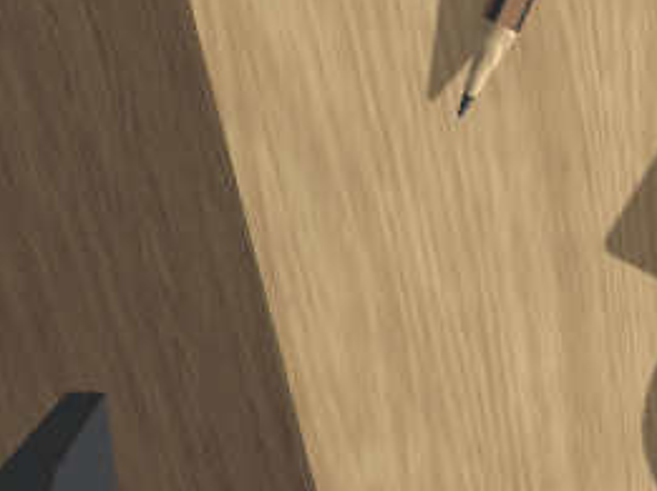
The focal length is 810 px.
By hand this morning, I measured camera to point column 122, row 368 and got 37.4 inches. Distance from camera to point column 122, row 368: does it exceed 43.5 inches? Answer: no
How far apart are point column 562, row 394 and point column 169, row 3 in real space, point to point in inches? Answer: 28.5 inches
